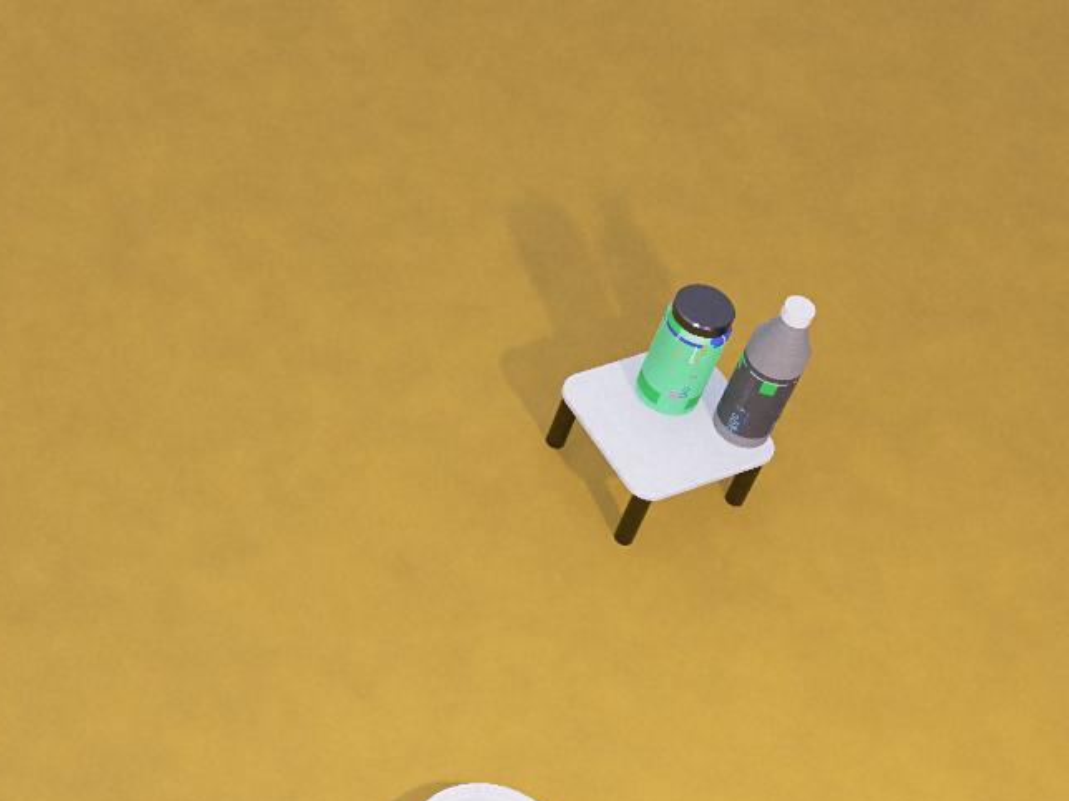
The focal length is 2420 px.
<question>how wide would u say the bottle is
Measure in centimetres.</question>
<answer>Approx. 6 centimeters</answer>
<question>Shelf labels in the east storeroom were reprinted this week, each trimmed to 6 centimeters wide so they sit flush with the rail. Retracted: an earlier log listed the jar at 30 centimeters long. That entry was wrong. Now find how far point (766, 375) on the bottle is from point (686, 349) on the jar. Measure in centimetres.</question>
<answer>Approx. 8 centimeters</answer>
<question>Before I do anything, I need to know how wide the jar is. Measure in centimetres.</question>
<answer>Approx. 6 centimeters</answer>
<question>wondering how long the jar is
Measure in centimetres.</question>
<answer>Approx. 14 centimeters</answer>
